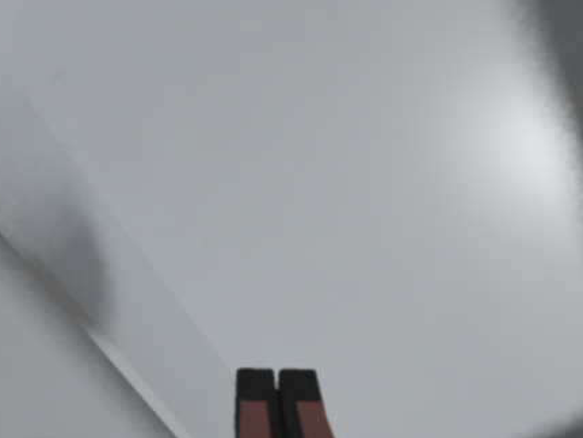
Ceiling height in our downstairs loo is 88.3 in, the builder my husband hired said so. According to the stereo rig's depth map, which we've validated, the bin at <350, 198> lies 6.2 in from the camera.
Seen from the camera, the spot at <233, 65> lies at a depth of 5.5 in.
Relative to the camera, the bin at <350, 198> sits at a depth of 6.2 in.
